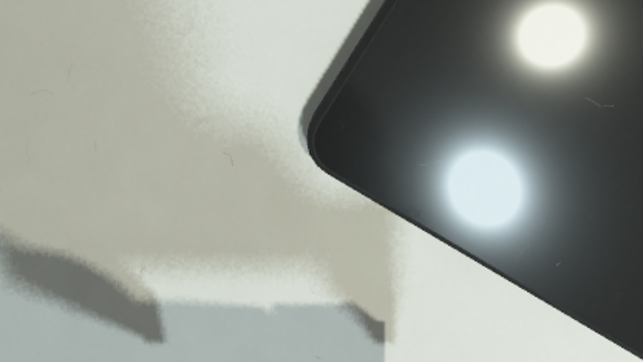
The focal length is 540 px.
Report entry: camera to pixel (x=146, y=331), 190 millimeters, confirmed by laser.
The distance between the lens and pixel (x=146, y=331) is 190 millimeters.
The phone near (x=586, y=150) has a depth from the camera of 146 millimeters.
